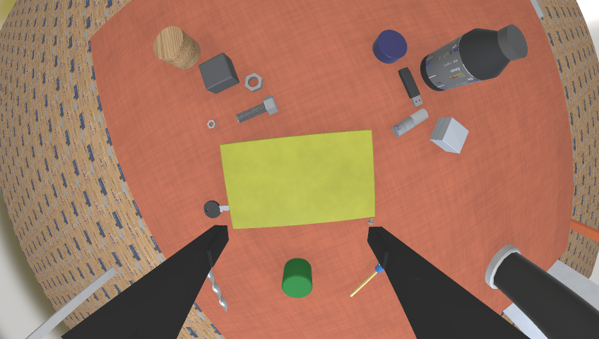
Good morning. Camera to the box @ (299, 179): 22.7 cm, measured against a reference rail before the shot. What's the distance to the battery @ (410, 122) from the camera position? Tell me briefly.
It's 22.4 cm away.
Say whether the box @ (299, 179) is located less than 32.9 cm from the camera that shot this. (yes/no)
Yes
